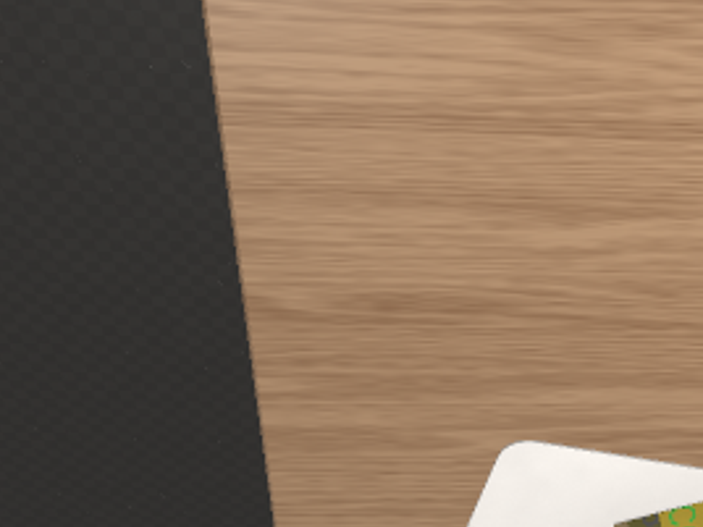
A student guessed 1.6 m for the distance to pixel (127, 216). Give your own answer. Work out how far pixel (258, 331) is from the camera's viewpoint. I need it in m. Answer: 0.348
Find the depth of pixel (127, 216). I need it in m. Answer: 1.55
